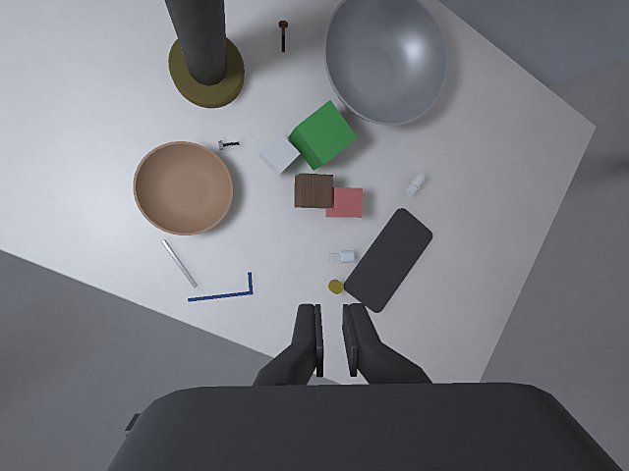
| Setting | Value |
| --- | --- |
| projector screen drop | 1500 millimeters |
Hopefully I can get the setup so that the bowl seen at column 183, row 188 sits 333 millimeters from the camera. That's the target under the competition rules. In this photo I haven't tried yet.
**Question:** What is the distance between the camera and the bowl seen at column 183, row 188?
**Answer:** 421 millimeters

